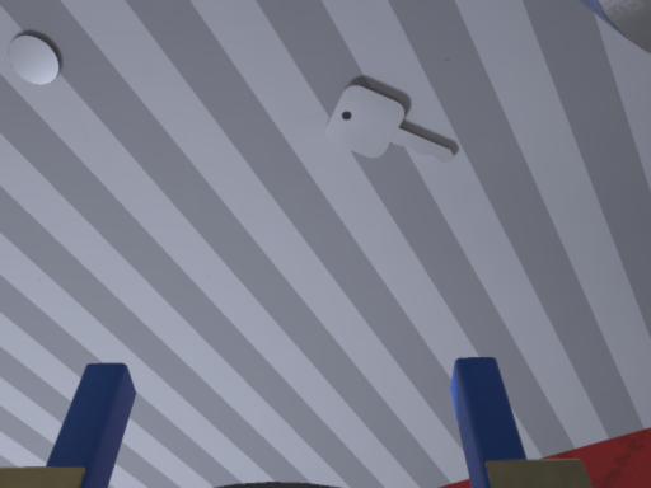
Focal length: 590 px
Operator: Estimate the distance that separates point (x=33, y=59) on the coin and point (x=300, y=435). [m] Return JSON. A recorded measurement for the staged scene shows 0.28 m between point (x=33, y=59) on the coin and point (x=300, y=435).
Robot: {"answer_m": 0.28}
